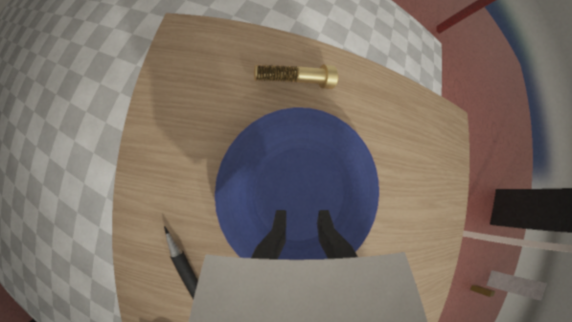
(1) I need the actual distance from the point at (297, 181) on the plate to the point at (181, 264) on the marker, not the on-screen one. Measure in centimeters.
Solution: 12.8 centimeters
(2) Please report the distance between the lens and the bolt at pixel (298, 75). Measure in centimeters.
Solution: It's 18.8 centimeters away.
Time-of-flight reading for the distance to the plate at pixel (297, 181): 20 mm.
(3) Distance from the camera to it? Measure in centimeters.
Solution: I think there's been a mix-up: it looks like 19.6 centimeters, not 20 mm.
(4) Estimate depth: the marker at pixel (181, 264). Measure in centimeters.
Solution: Maybe 15.4 centimeters.
